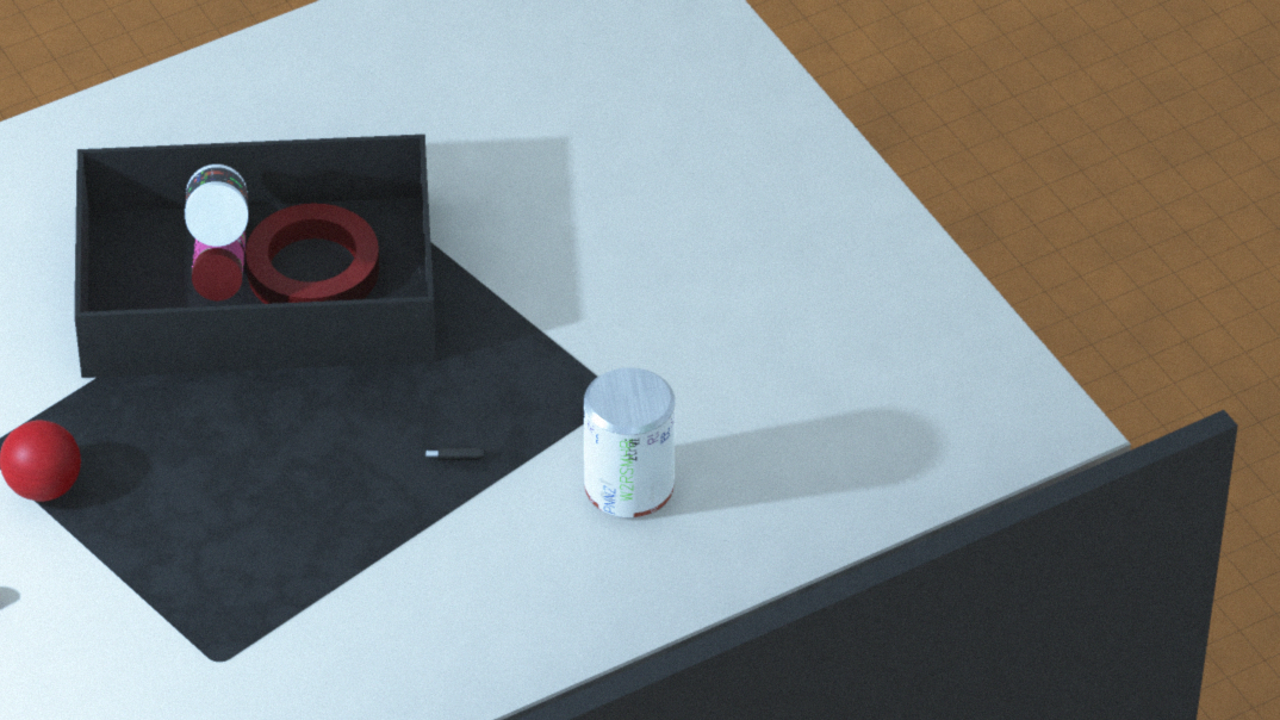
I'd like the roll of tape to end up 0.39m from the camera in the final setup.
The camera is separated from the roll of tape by 4.25m.
